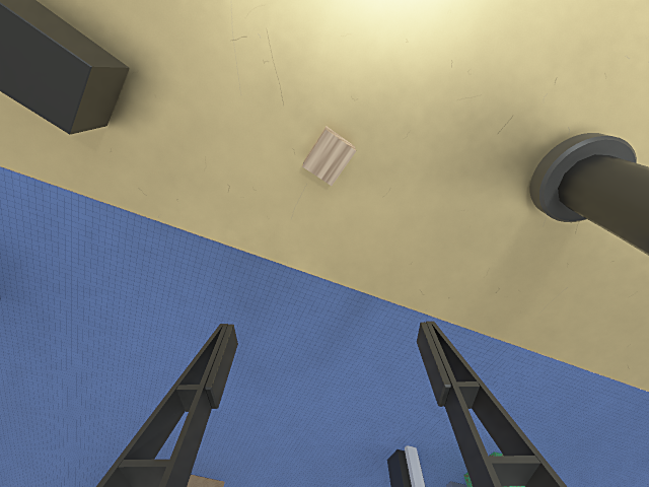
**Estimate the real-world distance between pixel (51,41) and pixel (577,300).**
24.1in

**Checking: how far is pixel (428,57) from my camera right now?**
10.7in

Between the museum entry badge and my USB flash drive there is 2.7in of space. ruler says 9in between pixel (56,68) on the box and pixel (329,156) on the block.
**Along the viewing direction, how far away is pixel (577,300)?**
15.9in

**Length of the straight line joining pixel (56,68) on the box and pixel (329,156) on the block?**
9in

